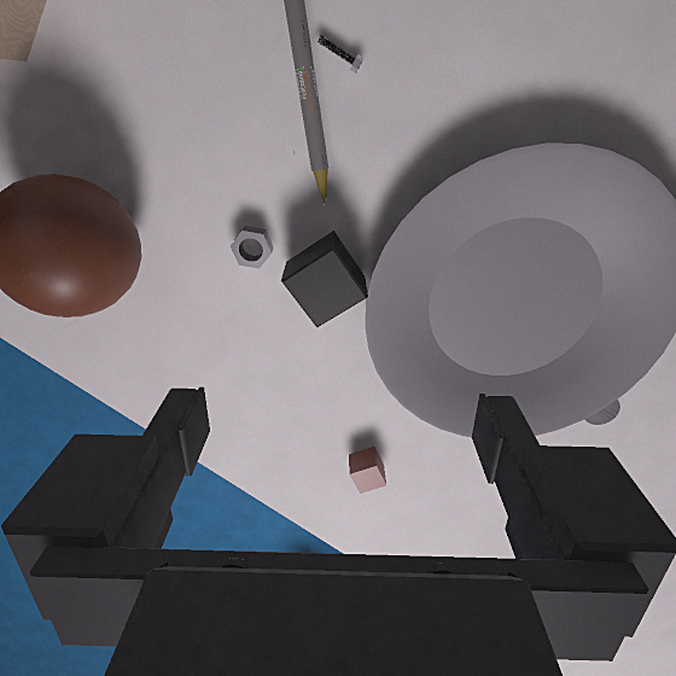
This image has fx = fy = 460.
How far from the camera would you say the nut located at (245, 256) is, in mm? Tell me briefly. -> 254 mm from the camera.
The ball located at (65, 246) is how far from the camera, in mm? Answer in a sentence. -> I'd estimate 194 mm.
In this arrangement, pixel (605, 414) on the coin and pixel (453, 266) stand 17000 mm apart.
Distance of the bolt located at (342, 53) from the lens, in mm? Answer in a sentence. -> The bolt located at (342, 53) sits about 210 mm away.
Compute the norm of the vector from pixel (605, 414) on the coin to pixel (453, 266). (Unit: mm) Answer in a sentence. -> I think there's been a mix-up: it looks like 155 mm, not 17000 mm.
